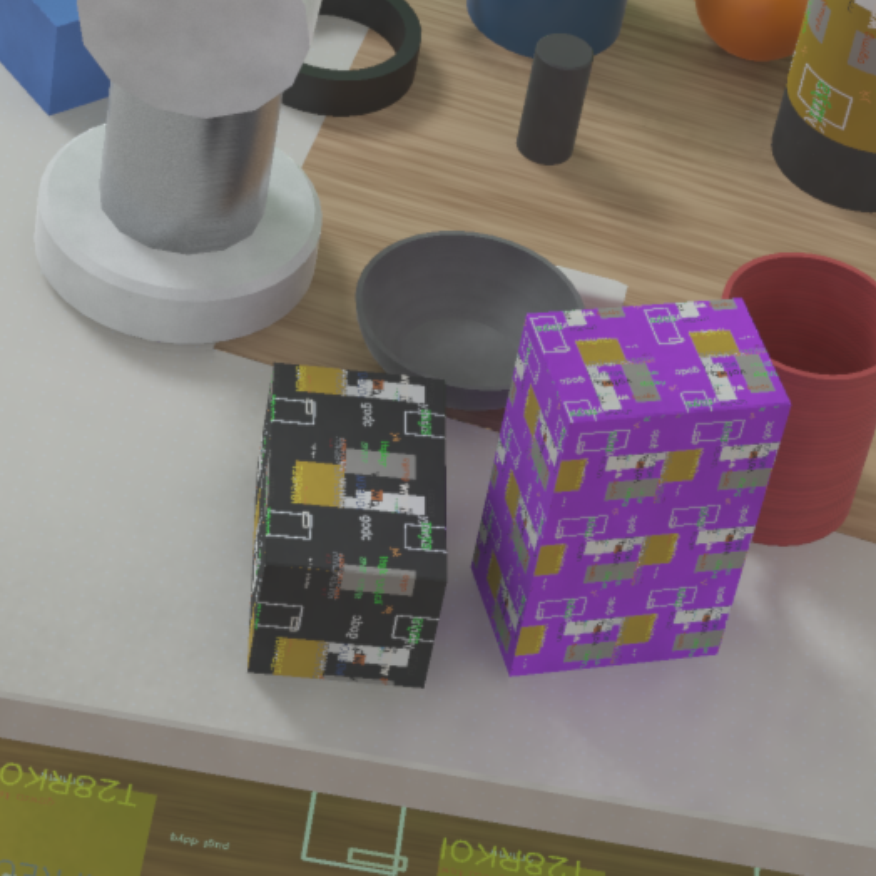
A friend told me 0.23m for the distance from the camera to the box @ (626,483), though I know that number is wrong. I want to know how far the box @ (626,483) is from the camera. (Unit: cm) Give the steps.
Physical span ≈ 11.5 cm
Edge pixels: (496, 458), (757, 516)
Span in pixels = √((757 - 496)² + (516 - 458)²) = 267 px
Focal length ≈ 3500 px
Depth = focal length × physical span / span in pixels = 3500 × 11.5 / 267 = 150.7 cm
